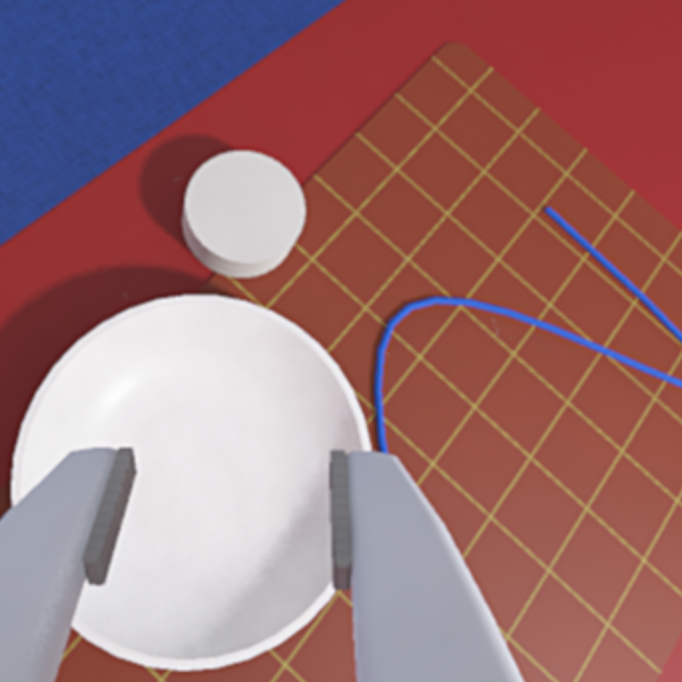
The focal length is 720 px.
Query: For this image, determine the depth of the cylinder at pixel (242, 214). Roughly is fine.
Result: The cylinder at pixel (242, 214) sits about 0.31 m away.
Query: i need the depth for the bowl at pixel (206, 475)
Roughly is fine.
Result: Somewhere near 0.3 m.
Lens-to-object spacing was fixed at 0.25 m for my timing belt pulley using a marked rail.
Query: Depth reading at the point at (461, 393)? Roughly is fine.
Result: Roughly 0.34 m.
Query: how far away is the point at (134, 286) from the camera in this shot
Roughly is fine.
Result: 0.31 m from the camera.
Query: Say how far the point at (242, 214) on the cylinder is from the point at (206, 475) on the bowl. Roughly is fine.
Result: 0.11 m
